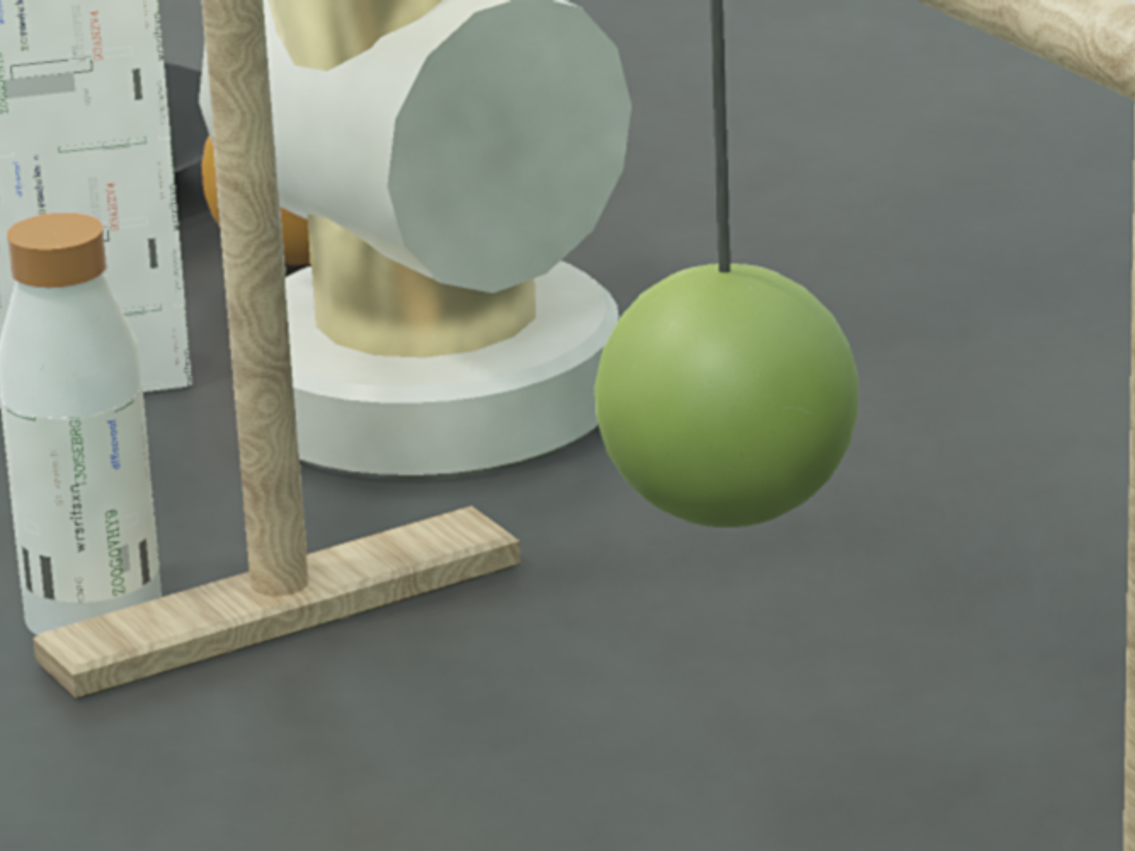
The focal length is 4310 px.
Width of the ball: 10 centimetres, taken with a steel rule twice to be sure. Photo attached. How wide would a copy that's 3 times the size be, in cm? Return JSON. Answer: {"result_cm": 30}
